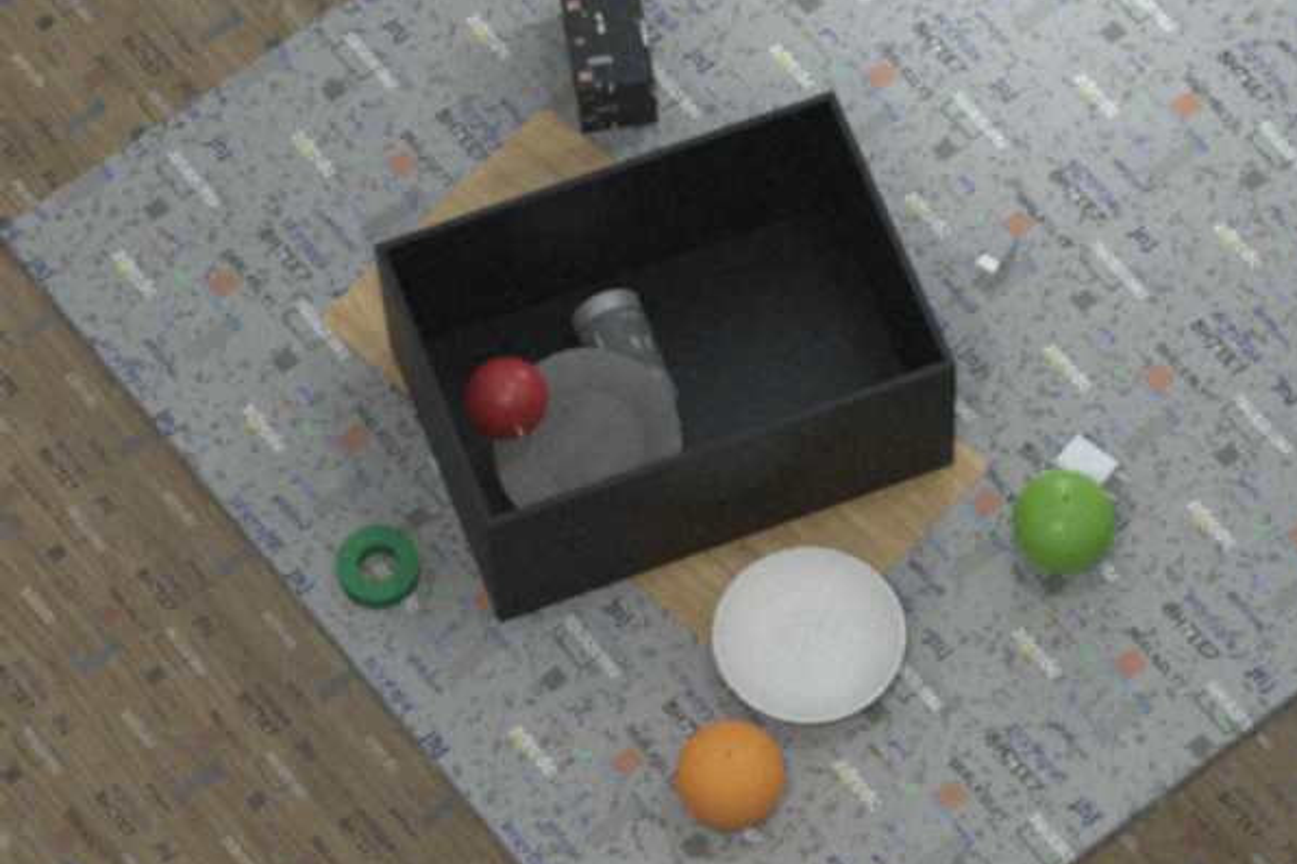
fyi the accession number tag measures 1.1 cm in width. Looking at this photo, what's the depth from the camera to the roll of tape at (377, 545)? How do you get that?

True span ≈ 6.4 cm
Edge pixels: (336, 566), (418, 566)
Span in pixels = 418 − 336 = 82 px
Focal length ≈ 5650 px
Depth = focal length × true span ÷ span in pixels = 5650 × 6.4 ÷ 82 = 441.0 cm
